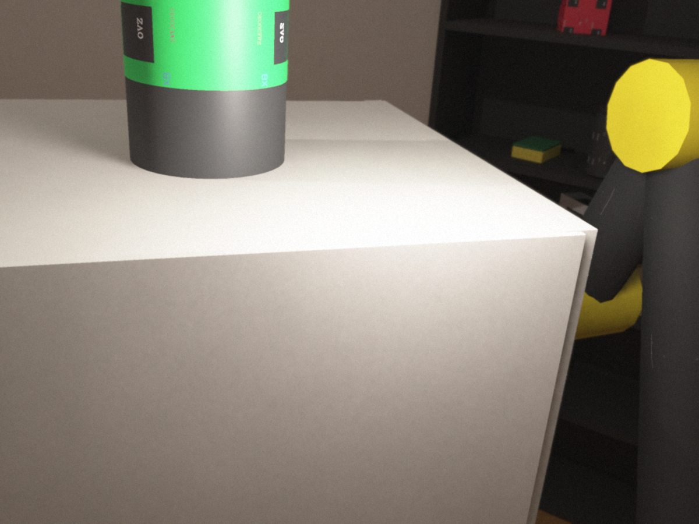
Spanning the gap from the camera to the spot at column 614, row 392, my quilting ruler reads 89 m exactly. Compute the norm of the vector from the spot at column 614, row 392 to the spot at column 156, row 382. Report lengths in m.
Roughly 1.753 m
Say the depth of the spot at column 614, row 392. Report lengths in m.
About 1.82 m, going by the photo. Is 89 m a typo?
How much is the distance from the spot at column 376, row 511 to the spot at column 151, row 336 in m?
Roughly 0.134 m
